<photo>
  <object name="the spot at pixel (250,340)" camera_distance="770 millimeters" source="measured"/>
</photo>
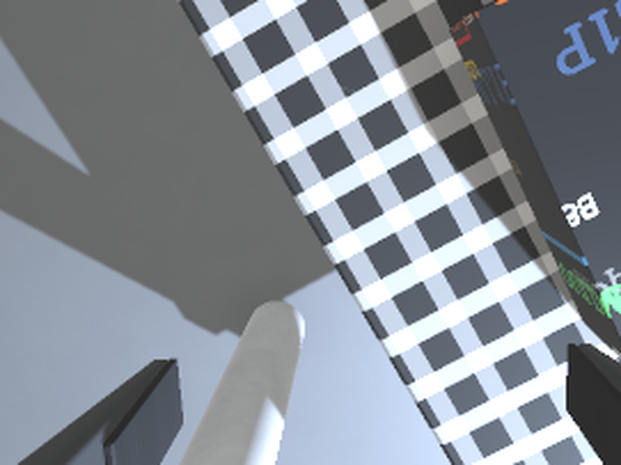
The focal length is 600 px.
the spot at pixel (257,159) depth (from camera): 869 millimeters.
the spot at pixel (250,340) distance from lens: 770 millimeters.
